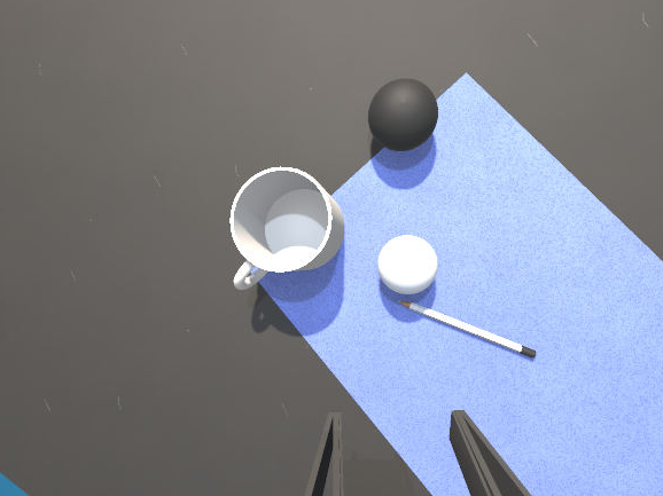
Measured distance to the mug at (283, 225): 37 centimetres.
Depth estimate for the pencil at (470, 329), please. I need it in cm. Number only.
33.4
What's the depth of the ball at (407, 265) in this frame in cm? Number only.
30.1
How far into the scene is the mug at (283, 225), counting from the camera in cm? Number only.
37
